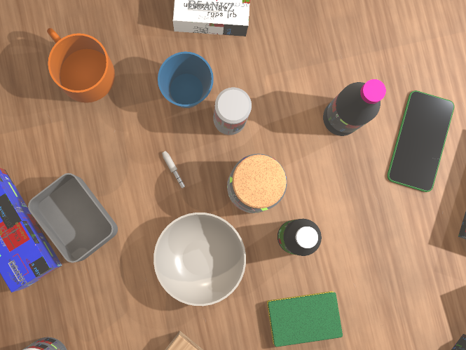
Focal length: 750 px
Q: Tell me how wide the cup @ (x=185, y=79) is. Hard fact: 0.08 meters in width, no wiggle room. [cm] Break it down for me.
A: Physical size = 8.0 cm (your figure)
There's nothing to calculate: the width is 8.0 cm.
